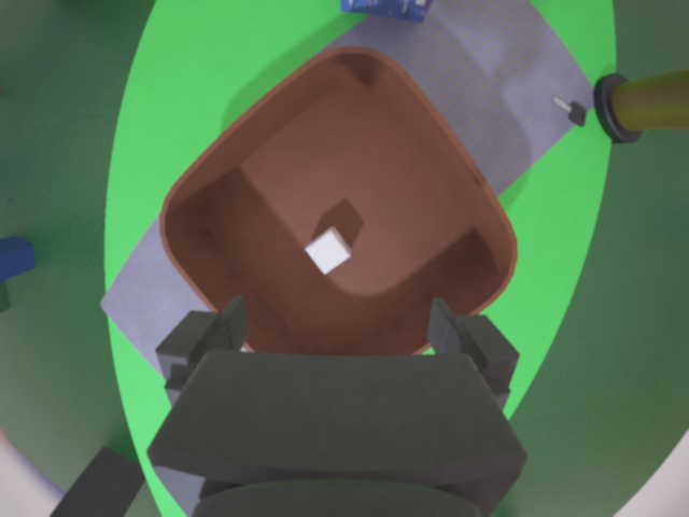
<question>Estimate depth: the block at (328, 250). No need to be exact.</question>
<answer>around 26 cm</answer>
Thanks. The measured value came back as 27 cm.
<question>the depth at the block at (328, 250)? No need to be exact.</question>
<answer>27 cm</answer>
